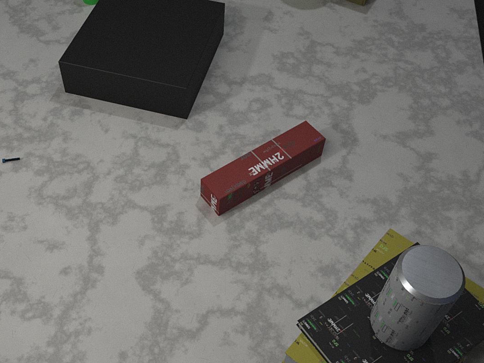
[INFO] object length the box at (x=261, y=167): 19.4 cm
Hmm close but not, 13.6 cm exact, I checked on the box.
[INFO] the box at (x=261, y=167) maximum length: 13.6 cm
